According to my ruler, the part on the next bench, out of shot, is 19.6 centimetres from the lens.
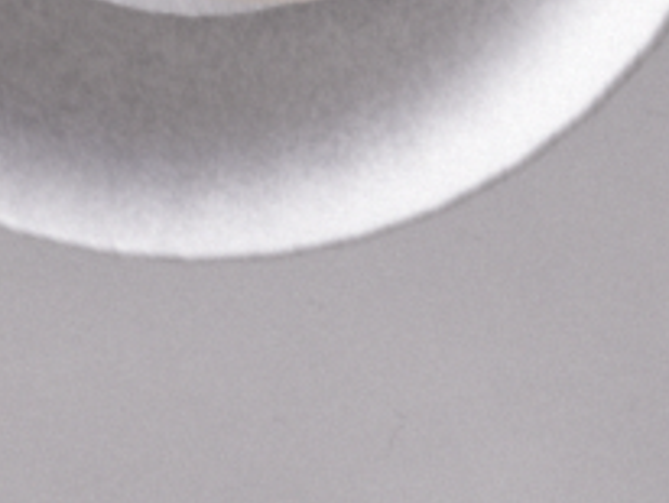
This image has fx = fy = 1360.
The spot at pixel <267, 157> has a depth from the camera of 22.2 centimetres.
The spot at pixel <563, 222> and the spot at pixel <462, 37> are 4.8 centimetres apart.
